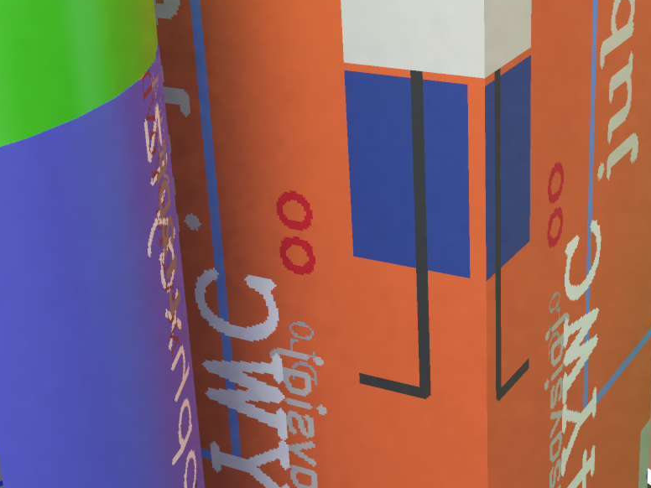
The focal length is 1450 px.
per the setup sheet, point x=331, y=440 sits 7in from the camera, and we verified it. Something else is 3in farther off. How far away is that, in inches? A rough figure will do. 10
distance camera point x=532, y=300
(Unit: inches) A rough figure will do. 7
